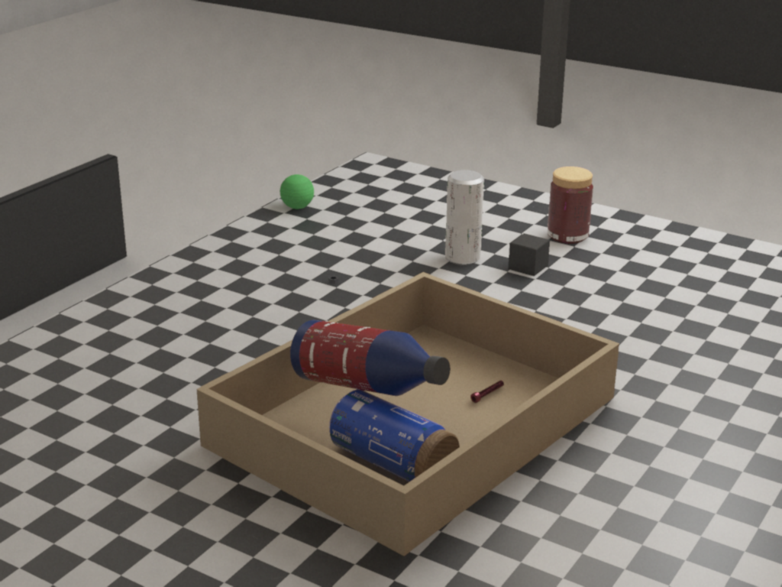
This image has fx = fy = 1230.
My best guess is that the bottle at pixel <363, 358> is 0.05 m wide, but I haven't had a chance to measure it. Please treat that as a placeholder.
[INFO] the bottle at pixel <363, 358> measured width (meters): 0.07
